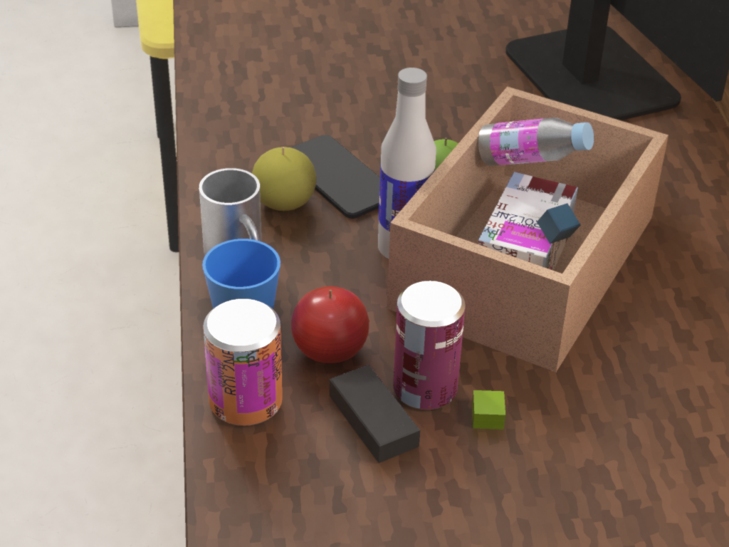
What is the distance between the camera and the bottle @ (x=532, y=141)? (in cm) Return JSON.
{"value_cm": 149}

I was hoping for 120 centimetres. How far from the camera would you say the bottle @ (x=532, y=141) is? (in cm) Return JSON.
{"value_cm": 149}

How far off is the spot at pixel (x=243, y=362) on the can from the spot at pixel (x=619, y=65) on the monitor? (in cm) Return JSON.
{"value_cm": 83}

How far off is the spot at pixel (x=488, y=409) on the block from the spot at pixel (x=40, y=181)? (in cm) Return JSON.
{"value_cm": 165}

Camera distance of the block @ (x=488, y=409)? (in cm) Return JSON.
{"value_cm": 134}

